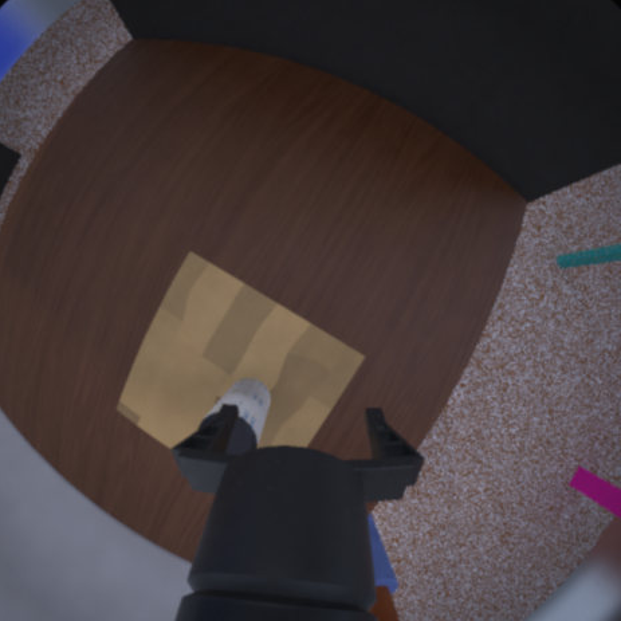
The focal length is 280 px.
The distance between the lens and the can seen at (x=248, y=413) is 22.5 cm.
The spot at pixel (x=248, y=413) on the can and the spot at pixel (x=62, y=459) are 45.8 cm apart.
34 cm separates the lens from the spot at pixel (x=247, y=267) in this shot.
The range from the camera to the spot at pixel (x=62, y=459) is 31.6 cm.
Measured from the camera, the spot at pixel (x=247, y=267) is 34 cm away.
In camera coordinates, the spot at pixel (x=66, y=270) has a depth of 32.5 cm.
